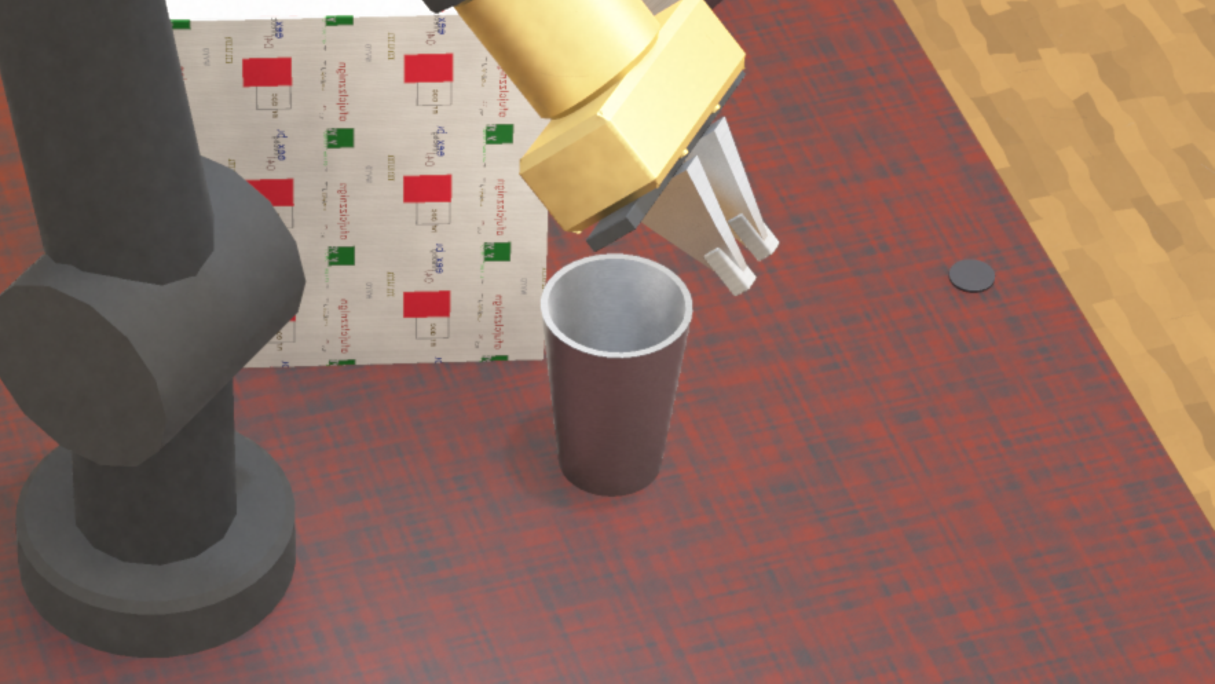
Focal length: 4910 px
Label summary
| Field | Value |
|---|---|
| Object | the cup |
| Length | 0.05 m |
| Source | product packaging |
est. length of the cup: 0.05 m
